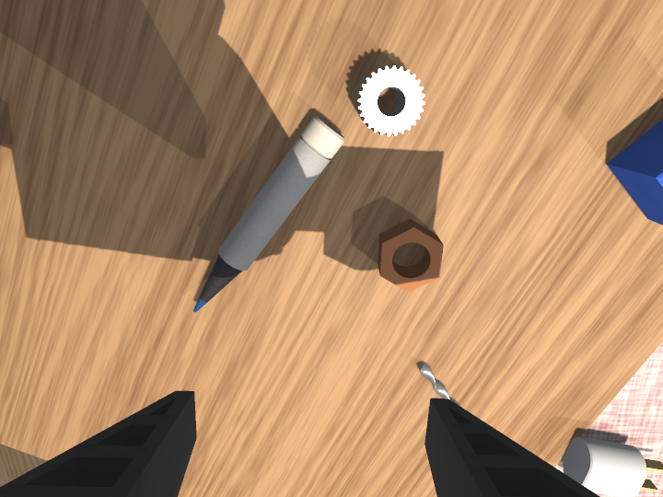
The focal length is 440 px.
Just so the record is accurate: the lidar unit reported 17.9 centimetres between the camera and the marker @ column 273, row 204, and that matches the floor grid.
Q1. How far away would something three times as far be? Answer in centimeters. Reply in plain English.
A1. That comes to 53.7 centimetres.

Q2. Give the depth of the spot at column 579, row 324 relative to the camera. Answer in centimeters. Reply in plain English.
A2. The depth is 21.2 centimetres.

